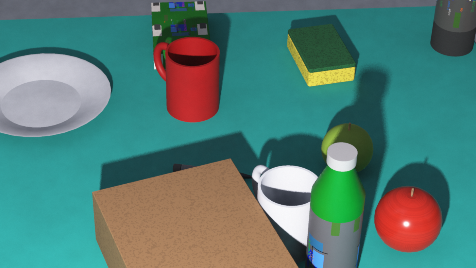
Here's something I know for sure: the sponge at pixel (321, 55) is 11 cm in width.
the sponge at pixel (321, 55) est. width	11 cm
